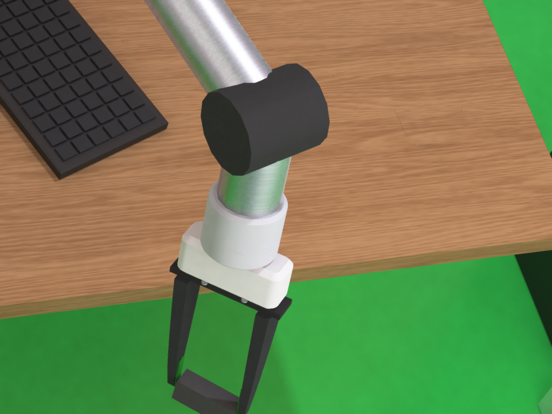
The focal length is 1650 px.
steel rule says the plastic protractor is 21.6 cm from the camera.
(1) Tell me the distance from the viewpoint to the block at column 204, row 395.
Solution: About 132.2 cm.
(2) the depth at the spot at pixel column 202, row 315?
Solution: About 252.4 cm.
